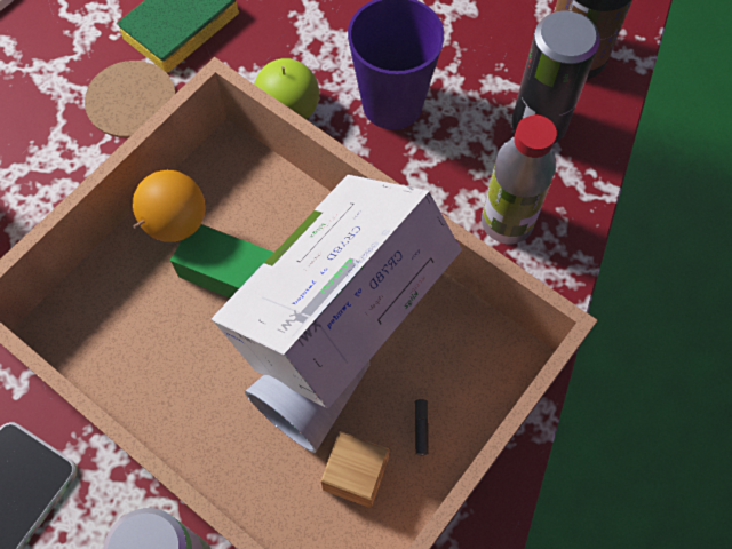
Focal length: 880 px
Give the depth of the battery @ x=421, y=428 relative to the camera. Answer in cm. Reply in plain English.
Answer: I'd estimate 71 centimeters.
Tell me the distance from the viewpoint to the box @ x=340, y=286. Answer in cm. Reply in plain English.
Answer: I'd estimate 62 centimeters.
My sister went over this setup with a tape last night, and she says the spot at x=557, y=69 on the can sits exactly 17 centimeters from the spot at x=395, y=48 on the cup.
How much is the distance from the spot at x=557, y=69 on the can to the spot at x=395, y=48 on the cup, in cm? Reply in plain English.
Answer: Straight line: 17 centimeters.
